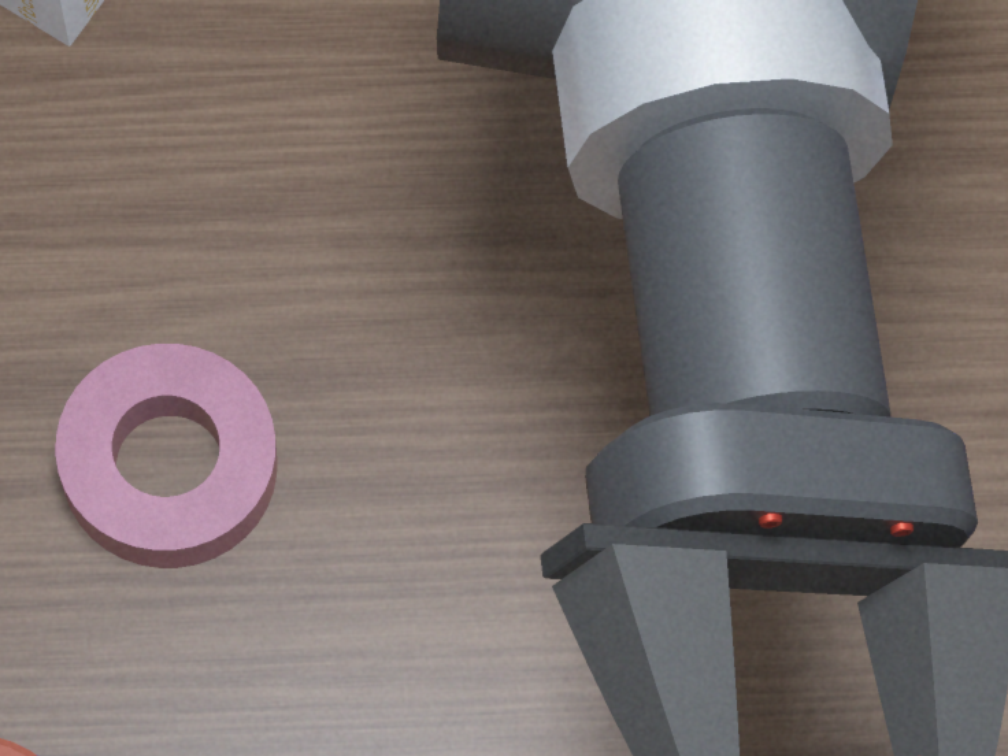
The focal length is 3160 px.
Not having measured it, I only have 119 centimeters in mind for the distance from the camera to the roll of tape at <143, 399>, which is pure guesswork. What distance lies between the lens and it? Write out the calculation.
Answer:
Actual span ~ 6.5 cm
Edges: (56, 456), (275, 456)
Span in the image = 275 - 56 = 219 px
Depth = focal length * actual span / span in the image = 3160 * 6.5 / 219 = 93.8 cm
